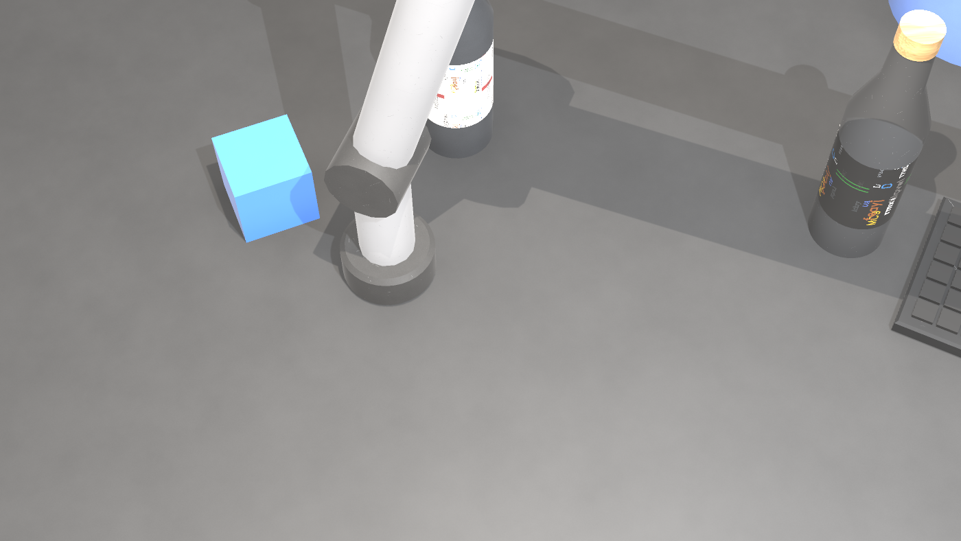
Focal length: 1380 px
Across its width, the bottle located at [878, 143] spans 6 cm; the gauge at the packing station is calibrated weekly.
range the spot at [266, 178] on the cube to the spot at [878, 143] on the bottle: 46 cm
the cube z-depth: 107 cm
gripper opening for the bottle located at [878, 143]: 6 cm
